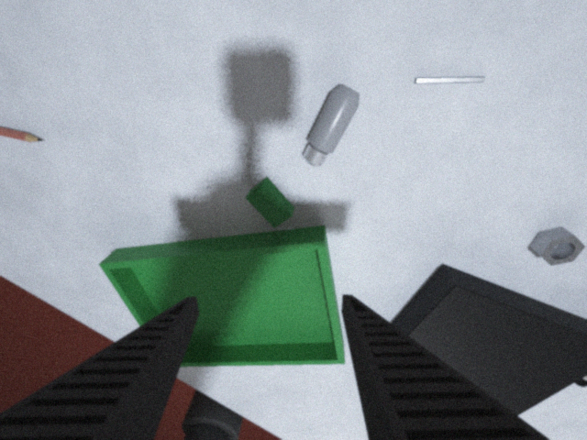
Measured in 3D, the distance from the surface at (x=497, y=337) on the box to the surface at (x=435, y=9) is 10.3 in.
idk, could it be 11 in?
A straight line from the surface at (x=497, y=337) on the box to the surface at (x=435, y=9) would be 10.3 in long.
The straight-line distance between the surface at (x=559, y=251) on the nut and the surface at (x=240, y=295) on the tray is 11.2 in.
